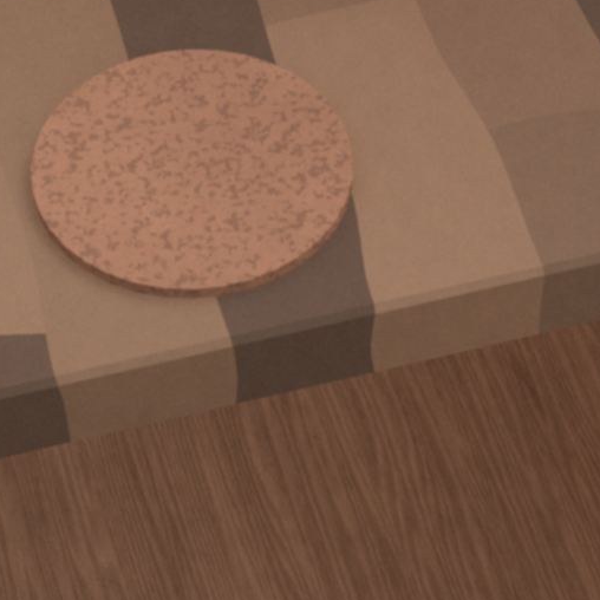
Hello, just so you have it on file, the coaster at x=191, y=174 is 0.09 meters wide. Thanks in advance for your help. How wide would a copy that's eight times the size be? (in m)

0.72 m

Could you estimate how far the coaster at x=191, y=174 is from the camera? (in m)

0.677 m

